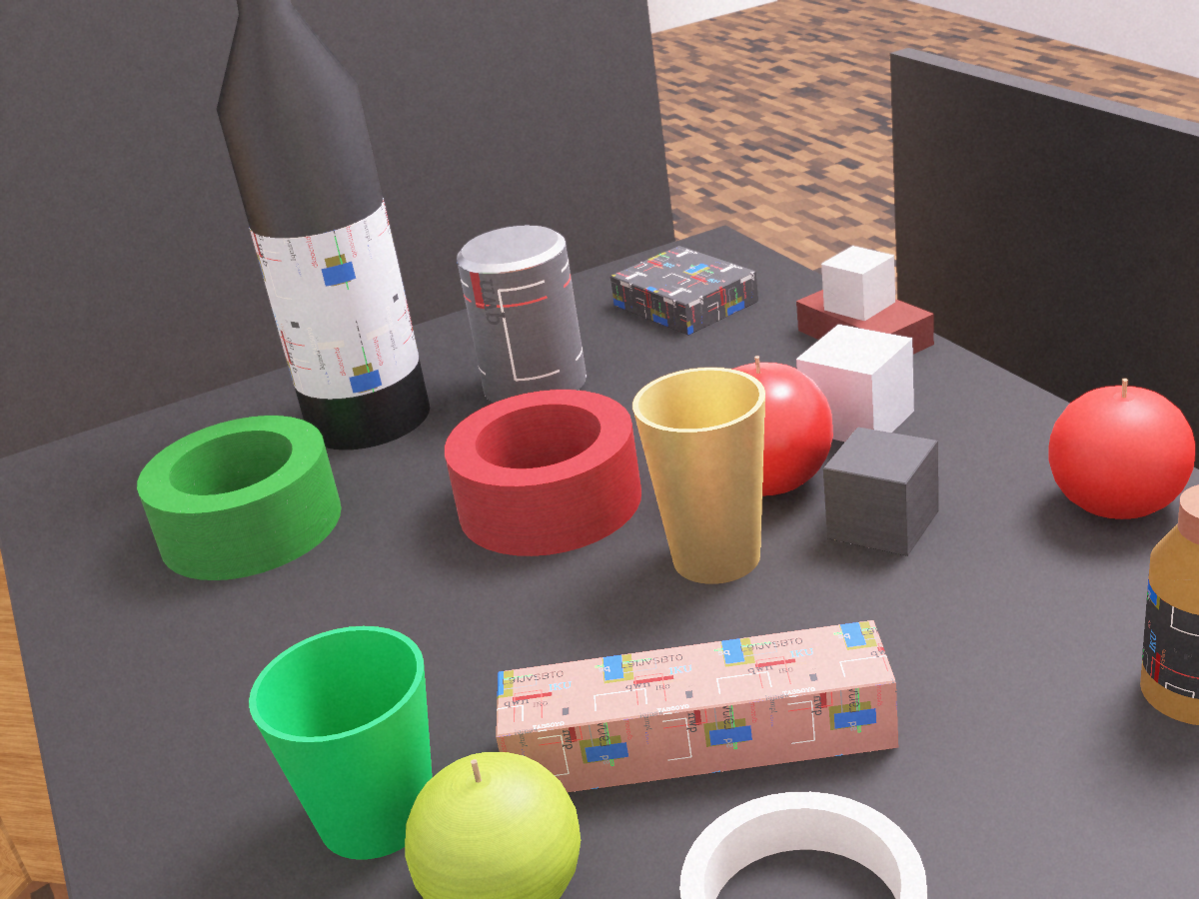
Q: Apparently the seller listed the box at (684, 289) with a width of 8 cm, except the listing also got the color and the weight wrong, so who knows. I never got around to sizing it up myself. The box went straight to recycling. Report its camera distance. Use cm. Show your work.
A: Physical size ≈ 9.8 cm
Edge pixels: (624, 270), (741, 309)
Size in pixels = √((741 − 624)² + (309 − 270)²) = 123 px
Focal length ≈ 1370 px
Depth = focal length × physical size / size in pixels = 1370 × 9.8 / 123 = 109.2 cm
